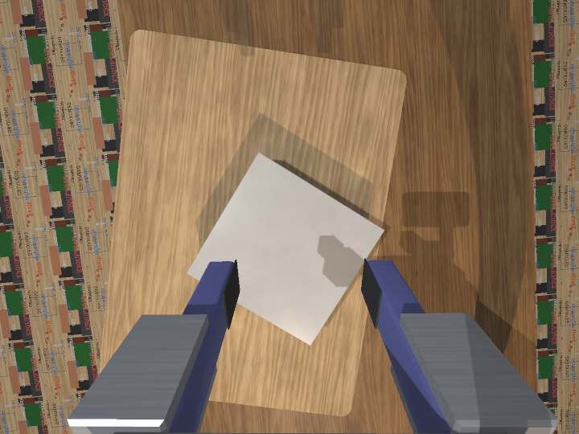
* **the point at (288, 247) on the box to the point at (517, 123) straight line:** 35.9 centimeters
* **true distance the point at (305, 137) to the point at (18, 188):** 133.5 centimeters
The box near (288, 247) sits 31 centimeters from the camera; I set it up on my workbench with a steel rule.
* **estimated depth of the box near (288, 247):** 31 centimeters
